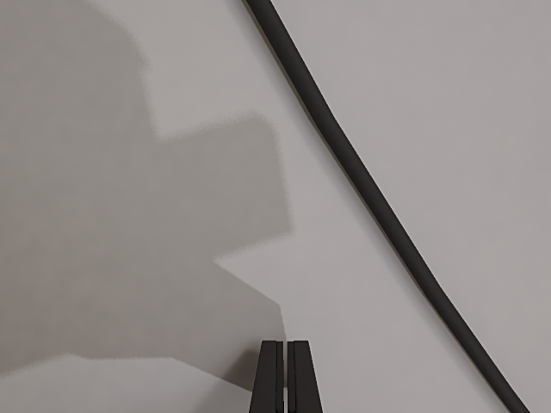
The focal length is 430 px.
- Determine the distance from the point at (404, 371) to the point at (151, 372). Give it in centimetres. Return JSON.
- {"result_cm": 7.8}
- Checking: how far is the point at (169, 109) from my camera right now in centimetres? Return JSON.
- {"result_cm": 10.9}
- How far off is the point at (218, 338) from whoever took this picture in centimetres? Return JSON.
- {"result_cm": 12.2}
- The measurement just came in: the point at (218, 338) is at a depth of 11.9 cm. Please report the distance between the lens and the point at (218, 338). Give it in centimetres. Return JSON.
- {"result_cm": 11.9}
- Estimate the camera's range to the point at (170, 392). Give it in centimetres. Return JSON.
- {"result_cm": 11.9}
